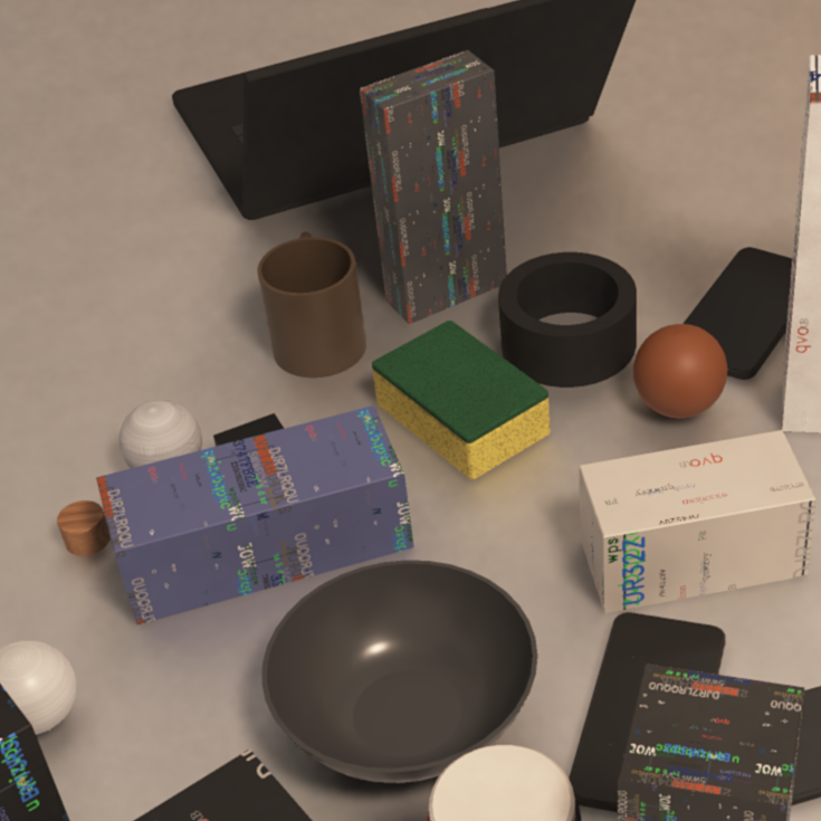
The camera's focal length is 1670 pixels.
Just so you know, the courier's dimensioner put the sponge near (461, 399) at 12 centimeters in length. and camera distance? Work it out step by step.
Physical size ≈ 12.0 cm, as given
Edge pixels: (399, 346), (524, 447)
Apparent size = √((524 - 399)² + (447 - 346)²) = 161 px
Distance from the camera = focal length × physical size / apparent size = 1670 × 12.0 / 161 = 124.5 cm
